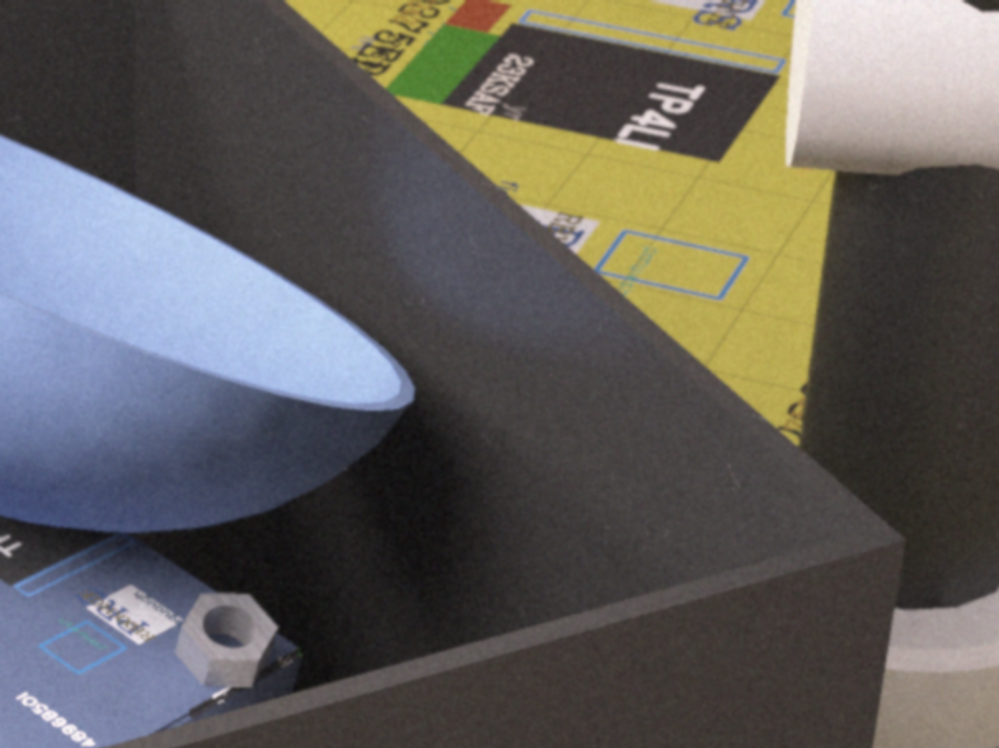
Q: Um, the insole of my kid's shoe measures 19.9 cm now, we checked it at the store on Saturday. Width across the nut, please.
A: 1.7 cm wide.
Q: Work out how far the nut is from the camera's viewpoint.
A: About 65.3 cm.
